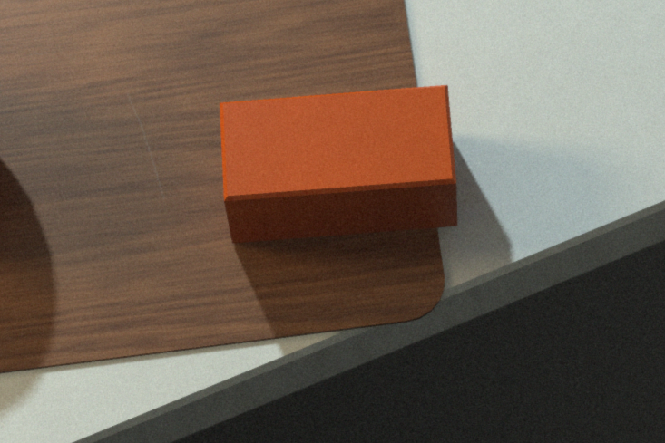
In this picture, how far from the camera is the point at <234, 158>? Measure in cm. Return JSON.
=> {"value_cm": 90.8}
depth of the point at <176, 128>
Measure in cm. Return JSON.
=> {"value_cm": 95.3}
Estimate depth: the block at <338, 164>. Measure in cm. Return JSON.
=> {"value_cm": 90.5}
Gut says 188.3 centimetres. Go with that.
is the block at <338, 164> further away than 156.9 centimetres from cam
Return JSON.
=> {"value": false}
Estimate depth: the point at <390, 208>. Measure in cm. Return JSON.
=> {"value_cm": 91.4}
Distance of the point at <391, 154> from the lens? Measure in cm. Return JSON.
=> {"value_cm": 90.6}
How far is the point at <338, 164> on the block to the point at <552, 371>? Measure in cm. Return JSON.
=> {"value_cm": 88.2}
